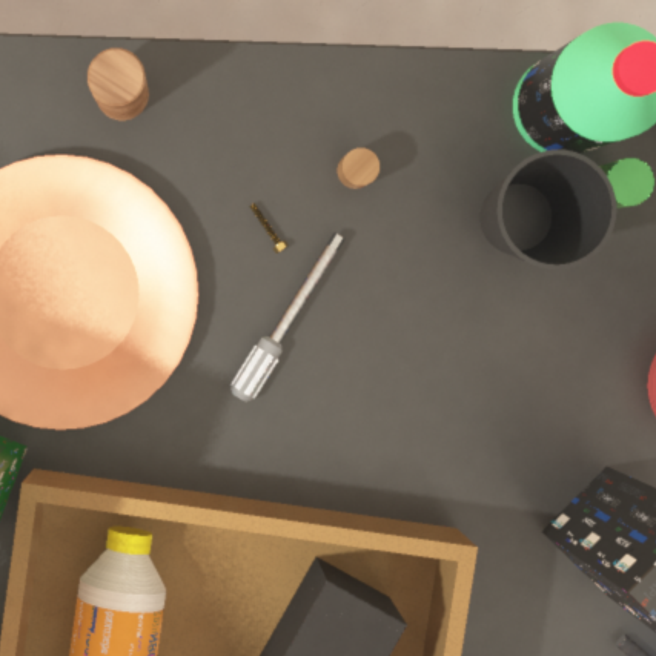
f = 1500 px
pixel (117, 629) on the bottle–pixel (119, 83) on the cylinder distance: 14 in.
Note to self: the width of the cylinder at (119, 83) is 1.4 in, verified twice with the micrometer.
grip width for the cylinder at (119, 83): 1.4 in.
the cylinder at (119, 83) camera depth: 38 in.
